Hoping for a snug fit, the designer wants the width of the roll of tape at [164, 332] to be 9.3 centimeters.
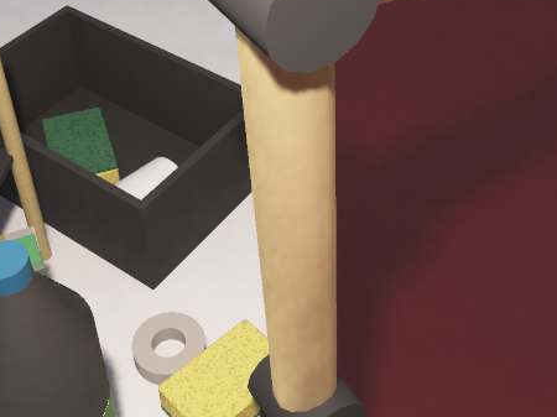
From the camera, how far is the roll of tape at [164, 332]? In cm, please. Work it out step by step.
Real size: about 7.1 cm
Opposite edges: (135, 366), (195, 319)
Size in pixels = sqrt((195 - 135)^2 + (366 - 319)^2) = 76 px
Focal length: about 870 px
Distance from the camera = focal length * real size / size in pixels = 870 * 7.1 / 76 = 81.3 cm
